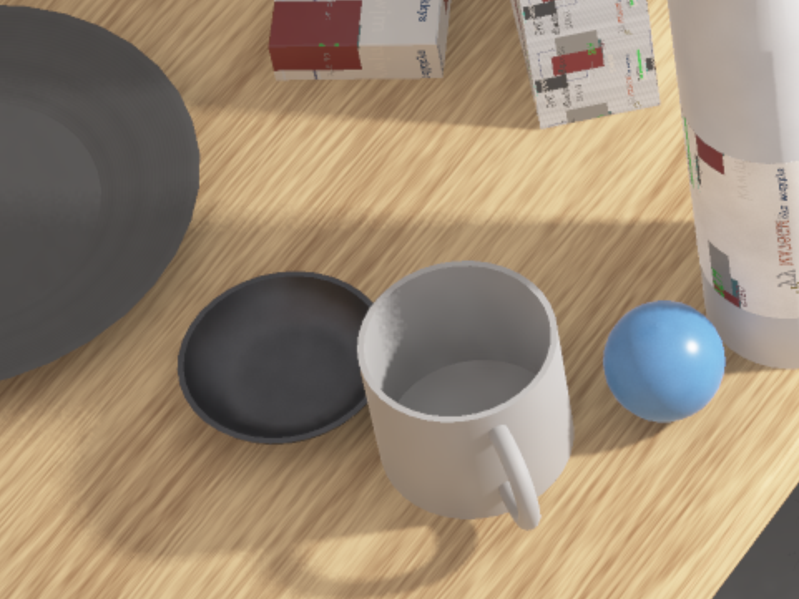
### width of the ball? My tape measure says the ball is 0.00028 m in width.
About 0.06 m, going by the photo. Is 0.00028 m a typo?

